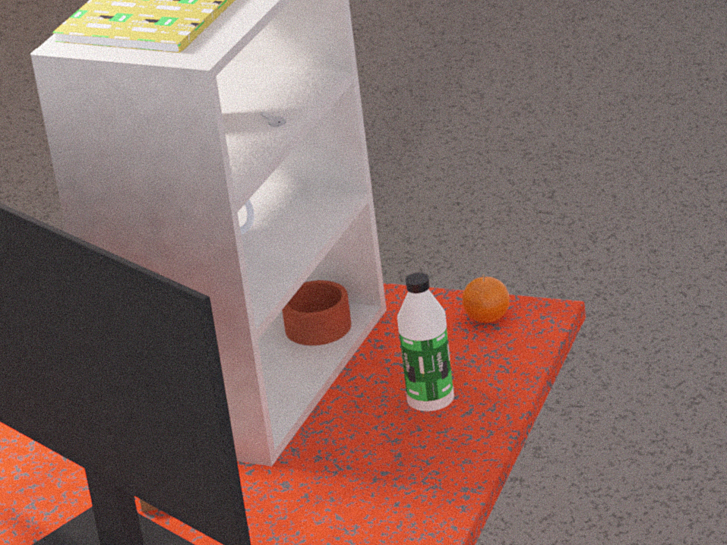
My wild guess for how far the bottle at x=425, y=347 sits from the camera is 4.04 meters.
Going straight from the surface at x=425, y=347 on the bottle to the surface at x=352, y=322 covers 0.25 meters.
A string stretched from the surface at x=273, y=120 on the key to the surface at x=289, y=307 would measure 0.33 meters.
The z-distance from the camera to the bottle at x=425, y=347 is 2.94 meters.
